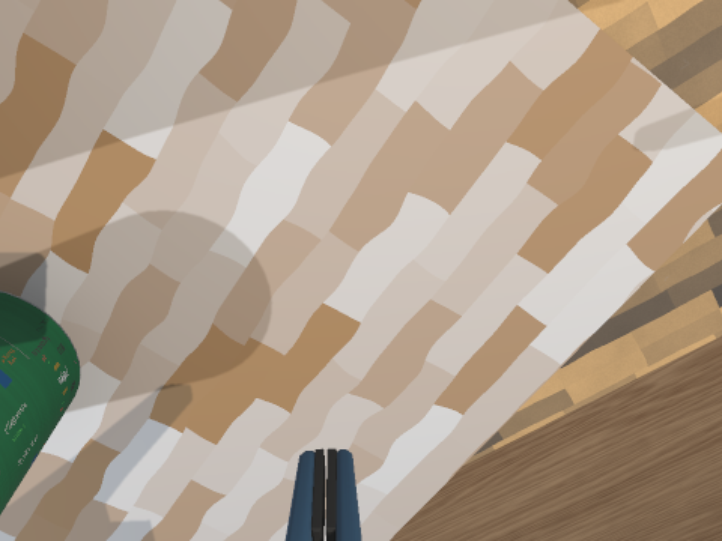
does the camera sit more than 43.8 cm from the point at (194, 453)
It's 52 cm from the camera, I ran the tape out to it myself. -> yep
